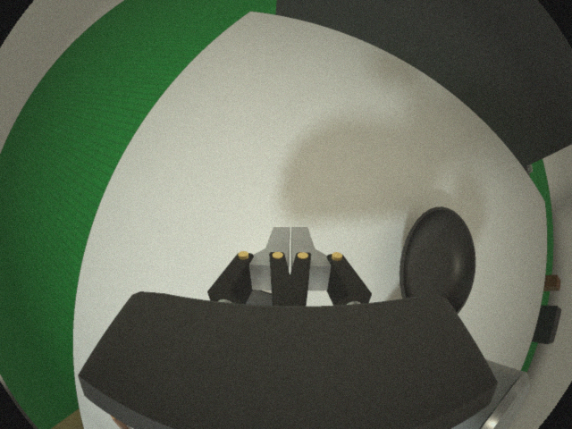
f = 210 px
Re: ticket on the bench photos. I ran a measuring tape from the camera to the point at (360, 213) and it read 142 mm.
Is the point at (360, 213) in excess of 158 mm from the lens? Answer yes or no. no
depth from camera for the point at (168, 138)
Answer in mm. 140 mm.
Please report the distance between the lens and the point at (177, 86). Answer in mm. That's 151 mm.
